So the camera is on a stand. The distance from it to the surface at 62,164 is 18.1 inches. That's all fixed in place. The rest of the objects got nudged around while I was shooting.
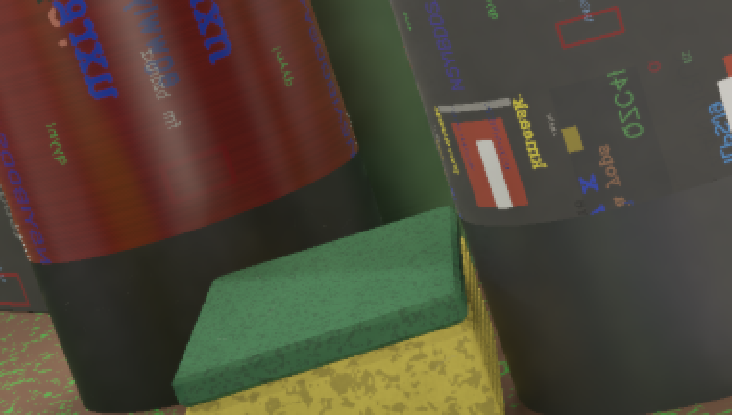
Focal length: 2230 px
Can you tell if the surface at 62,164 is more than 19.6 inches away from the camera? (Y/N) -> N
